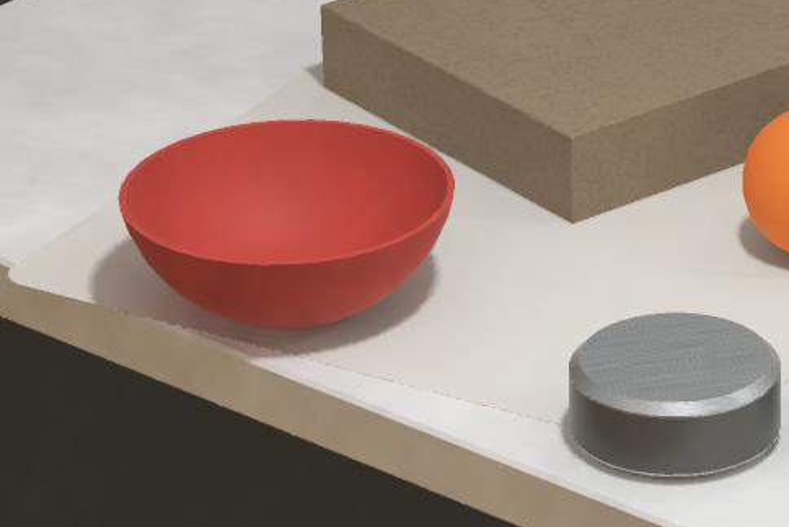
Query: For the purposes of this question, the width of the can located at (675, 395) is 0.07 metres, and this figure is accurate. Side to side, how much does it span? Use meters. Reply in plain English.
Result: Measured across, the can located at (675, 395) comes to 0.07 metres.
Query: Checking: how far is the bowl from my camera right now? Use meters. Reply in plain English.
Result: The depth of the bowl is 1.65 metres.
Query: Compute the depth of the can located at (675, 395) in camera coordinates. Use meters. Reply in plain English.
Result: The distance from the camera to the can located at (675, 395) is 1.49 metres.
